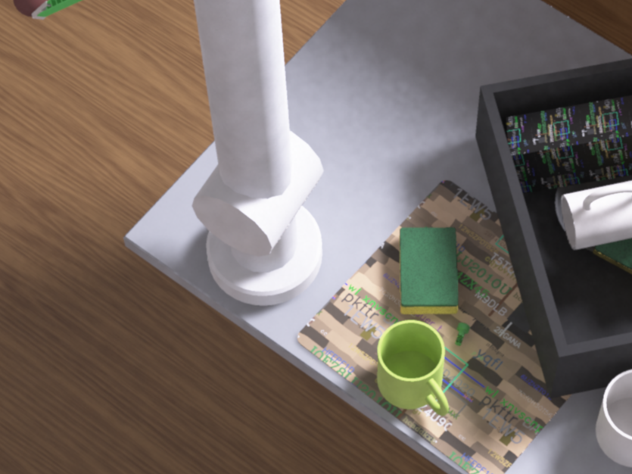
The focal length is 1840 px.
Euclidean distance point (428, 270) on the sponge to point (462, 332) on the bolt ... 0.3 ft.
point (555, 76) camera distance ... 7.5 ft.
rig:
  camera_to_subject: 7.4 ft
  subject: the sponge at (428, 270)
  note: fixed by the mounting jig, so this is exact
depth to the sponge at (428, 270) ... 7.4 ft.
